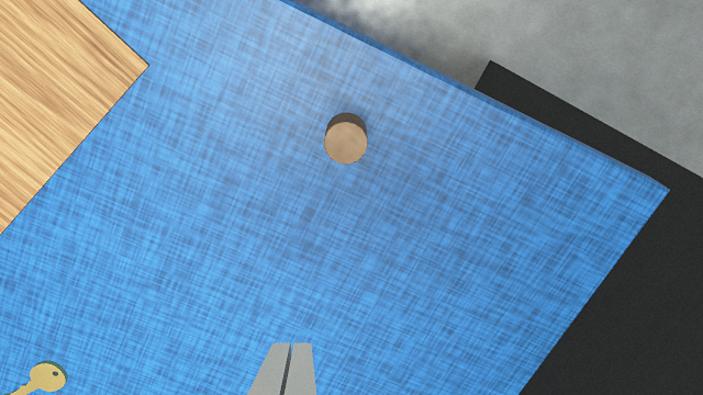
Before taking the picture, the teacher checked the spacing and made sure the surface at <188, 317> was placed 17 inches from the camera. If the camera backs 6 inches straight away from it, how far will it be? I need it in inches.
23 inches
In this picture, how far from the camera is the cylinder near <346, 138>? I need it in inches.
Roughly 13.7 inches
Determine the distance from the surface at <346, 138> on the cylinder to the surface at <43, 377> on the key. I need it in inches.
Roughly 13 inches
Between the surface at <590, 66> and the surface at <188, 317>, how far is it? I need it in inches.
Roughly 53.7 inches
